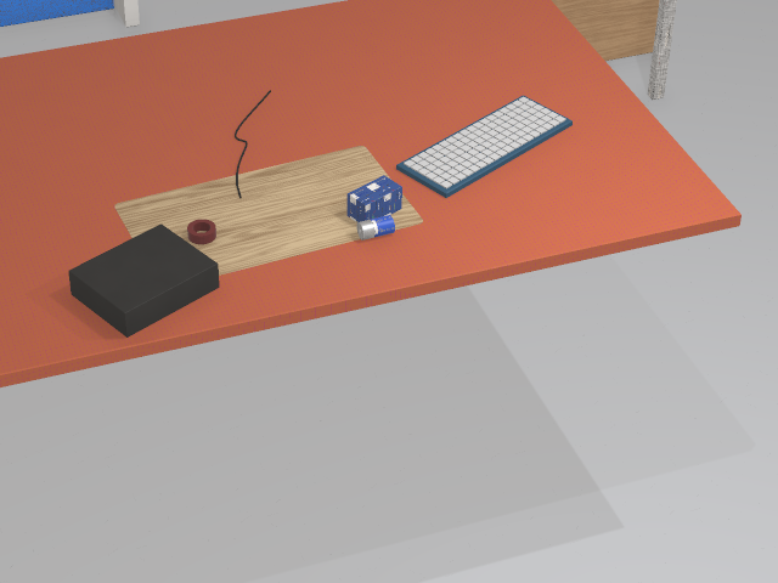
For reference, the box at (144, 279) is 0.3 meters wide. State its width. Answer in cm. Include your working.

Actual size ≈ 30.0 cm (as stated)
So the width is 30.0 cm.
